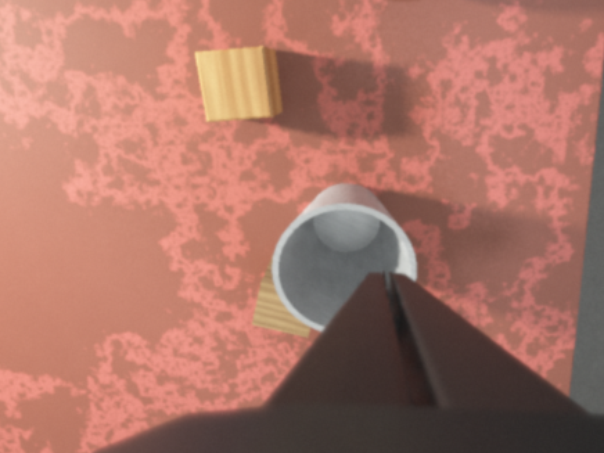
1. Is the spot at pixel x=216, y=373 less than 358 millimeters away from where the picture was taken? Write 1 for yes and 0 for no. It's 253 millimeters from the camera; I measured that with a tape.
1
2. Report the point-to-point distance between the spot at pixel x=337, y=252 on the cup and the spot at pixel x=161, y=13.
I get 134 millimeters.
